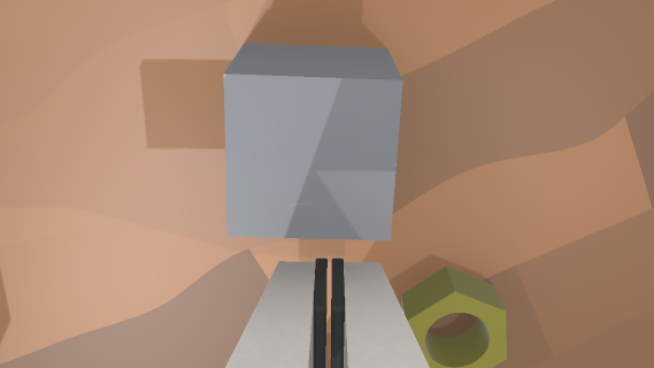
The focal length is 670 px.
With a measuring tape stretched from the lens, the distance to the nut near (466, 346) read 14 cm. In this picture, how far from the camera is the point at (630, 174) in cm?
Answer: 13
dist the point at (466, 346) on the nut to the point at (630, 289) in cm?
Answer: 4
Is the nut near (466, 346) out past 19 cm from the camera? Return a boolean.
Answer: False
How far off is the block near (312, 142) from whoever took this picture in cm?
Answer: 10
